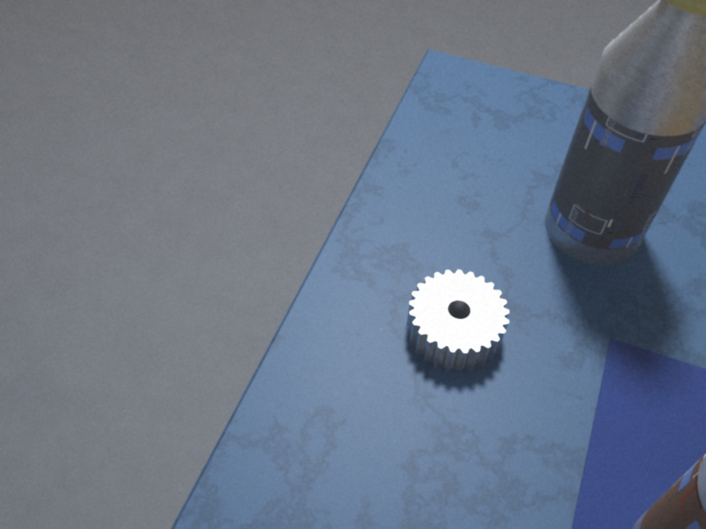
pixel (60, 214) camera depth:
63.8 in
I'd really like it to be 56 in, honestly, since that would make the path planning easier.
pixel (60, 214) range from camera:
63.8 in
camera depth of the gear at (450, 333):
14.9 in
